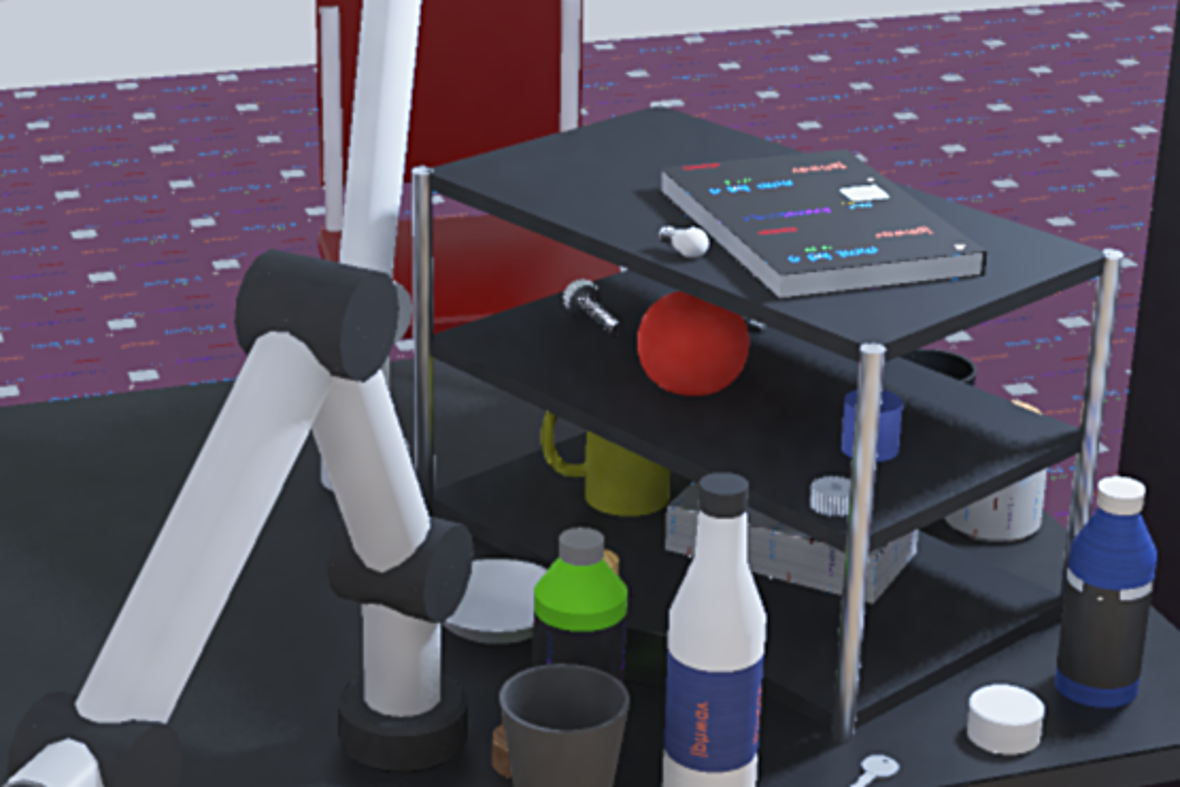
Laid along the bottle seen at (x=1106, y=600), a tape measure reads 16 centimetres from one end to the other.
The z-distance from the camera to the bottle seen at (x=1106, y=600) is 162 centimetres.
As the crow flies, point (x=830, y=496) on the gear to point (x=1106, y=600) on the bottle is 21 centimetres.
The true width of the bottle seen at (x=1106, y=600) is 6 centimetres.
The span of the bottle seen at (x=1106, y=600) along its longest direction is 16 centimetres.
